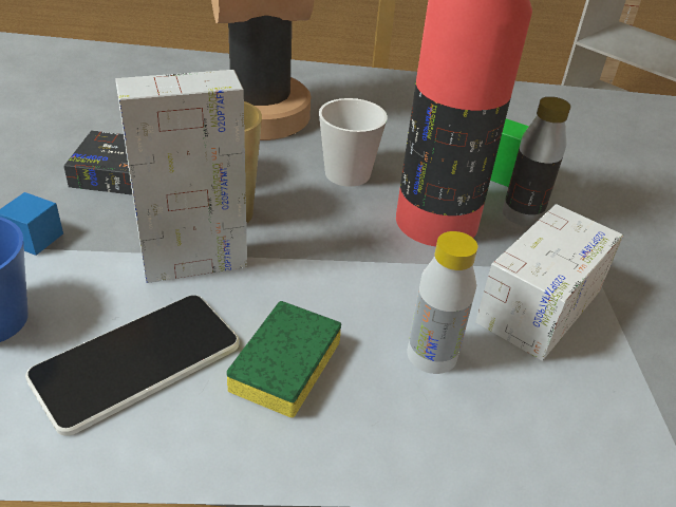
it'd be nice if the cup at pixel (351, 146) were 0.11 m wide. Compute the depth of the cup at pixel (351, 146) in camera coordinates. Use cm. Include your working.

Physical span ≈ 6.1 cm
Edges: (322, 135), (377, 149)
Span in pixels = √((377 − 322)² + (149 − 135)²) = 57 px
Focal length ≈ 690 px
Depth = focal length × physical span / span in pixels = 690 × 6.1 / 57 = 73.8 cm
